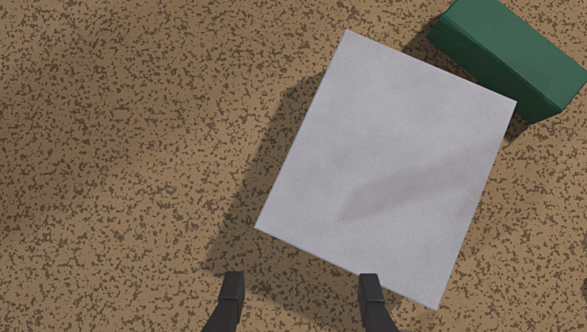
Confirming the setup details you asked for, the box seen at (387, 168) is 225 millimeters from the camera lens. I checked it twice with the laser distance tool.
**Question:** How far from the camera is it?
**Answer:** 225 millimeters

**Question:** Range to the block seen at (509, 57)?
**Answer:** 256 millimeters

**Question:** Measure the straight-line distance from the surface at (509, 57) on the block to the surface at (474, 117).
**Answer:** 60 millimeters

